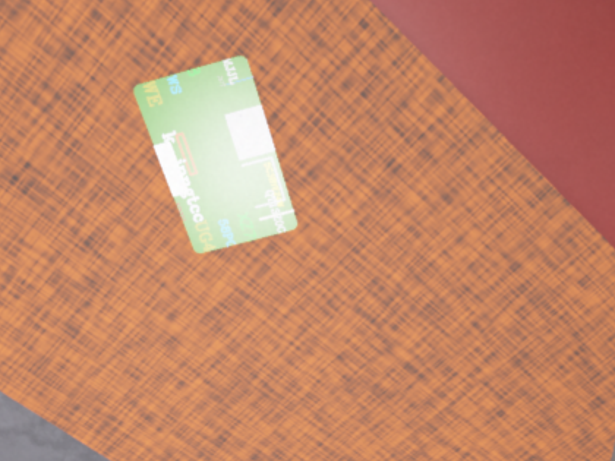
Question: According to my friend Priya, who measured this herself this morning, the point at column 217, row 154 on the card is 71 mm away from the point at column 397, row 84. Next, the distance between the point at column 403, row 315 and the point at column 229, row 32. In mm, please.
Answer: 130 mm

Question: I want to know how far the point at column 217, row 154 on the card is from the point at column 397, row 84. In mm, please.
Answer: 71 mm

